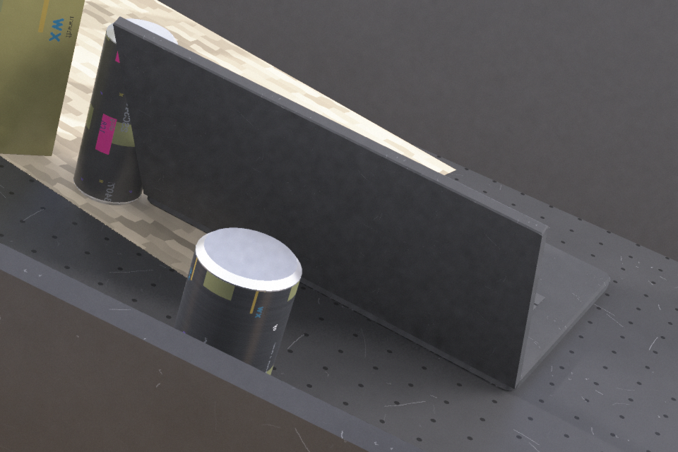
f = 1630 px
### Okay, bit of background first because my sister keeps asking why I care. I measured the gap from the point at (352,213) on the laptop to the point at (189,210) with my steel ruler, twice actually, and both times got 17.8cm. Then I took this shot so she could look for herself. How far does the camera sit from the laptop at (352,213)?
Around 109.6cm.

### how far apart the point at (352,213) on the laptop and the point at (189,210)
17.8cm.

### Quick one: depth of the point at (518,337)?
Around 109.7cm.

